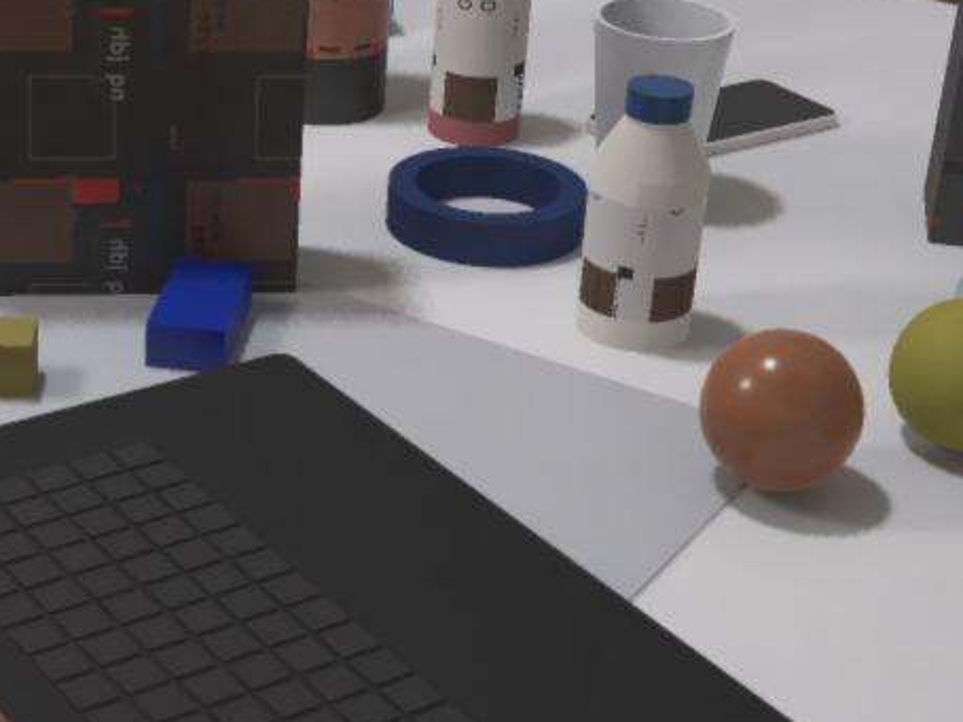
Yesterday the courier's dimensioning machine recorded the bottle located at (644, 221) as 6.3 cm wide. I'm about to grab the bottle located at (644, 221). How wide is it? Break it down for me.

Physical size ≈ 6.3 cm (given)
No estimate is needed, so the answer is 6.3 cm.
